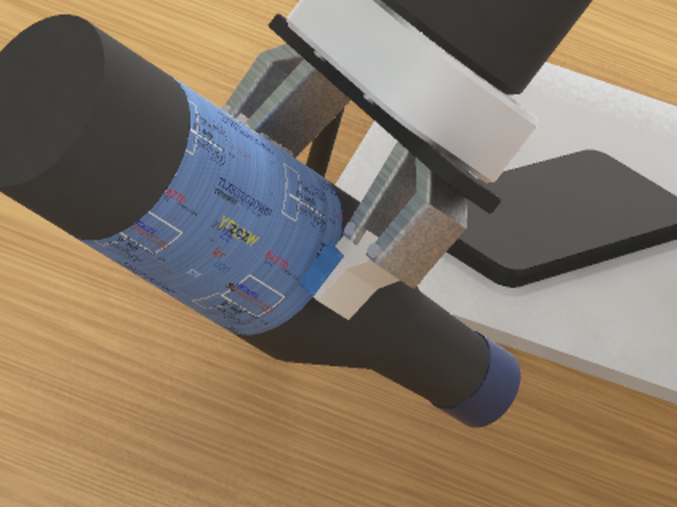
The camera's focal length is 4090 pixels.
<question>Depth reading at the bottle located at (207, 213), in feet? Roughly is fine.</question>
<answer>The z-distance from the camera to the bottle located at (207, 213) is 4 ft.</answer>
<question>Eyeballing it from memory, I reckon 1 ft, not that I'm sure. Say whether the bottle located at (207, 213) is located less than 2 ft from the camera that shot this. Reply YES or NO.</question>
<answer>NO</answer>
